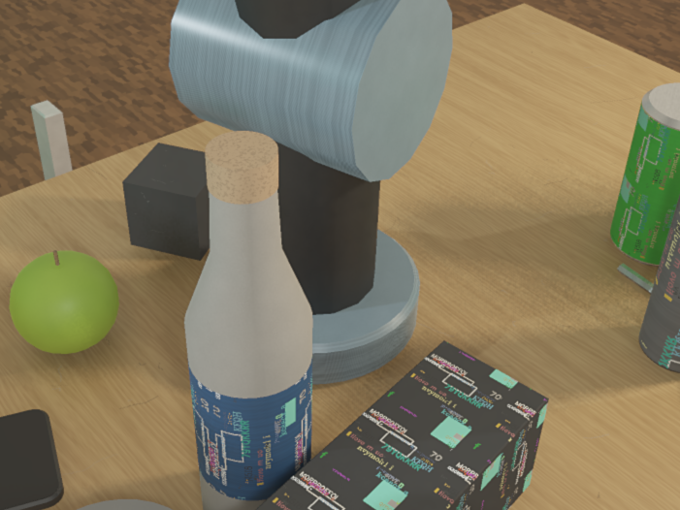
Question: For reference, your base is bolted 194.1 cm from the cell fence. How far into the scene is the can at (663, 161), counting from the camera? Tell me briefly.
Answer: The scene depth at the can at (663, 161) is 66.7 cm.

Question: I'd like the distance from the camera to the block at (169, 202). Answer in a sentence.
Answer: The z-distance from the camera to the block at (169, 202) is 68.9 cm.

